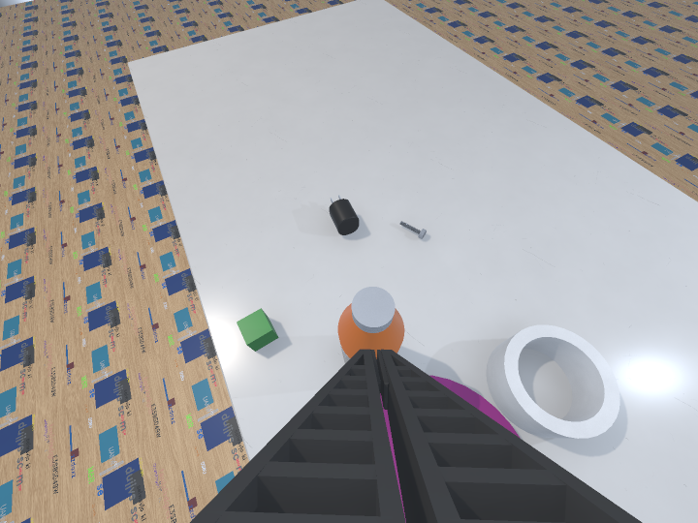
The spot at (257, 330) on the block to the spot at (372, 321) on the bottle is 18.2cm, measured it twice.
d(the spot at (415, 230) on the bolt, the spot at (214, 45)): 73.2cm
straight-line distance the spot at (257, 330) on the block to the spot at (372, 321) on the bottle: 18.2cm
